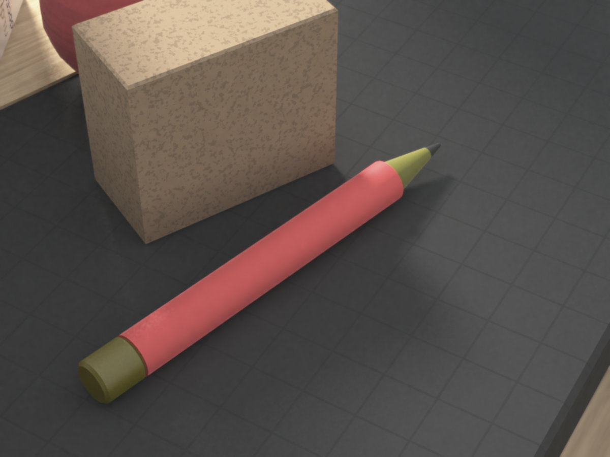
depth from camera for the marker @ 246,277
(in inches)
15
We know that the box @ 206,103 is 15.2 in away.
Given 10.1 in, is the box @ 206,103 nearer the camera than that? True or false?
false
